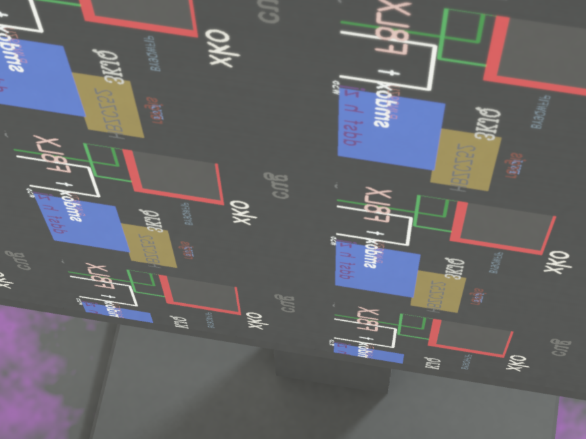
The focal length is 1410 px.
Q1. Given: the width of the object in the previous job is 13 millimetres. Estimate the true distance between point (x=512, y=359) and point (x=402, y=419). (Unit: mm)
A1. 115 millimetres

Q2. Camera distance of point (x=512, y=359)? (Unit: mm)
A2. 573 millimetres

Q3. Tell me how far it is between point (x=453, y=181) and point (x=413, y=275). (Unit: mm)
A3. 82 millimetres

